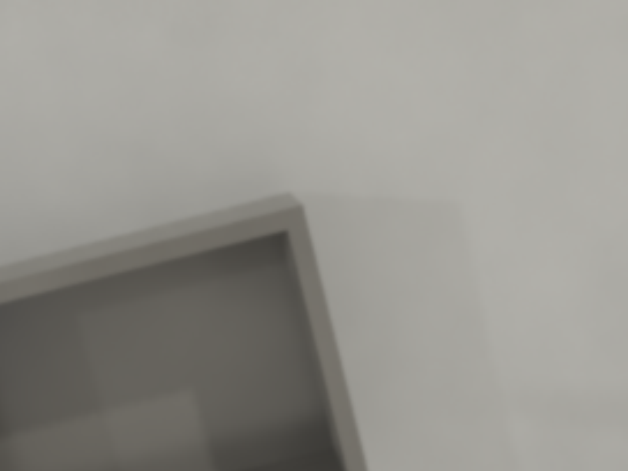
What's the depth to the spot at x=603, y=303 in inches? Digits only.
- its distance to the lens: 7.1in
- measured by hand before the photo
7.1

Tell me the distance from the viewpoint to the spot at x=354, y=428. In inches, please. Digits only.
6

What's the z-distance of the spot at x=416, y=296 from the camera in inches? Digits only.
6.9

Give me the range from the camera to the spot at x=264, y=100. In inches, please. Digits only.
6.4

